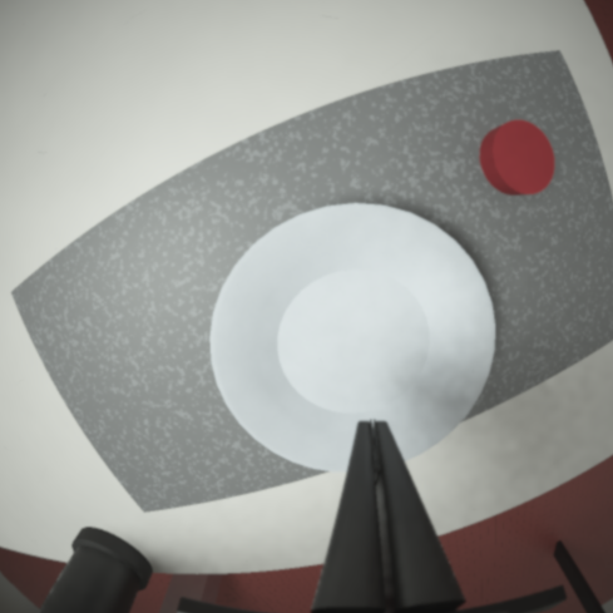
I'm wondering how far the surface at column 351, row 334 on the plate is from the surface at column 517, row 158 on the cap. about 5.2 inches
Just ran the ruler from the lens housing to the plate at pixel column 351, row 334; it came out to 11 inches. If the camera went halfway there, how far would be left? 5.5 inches
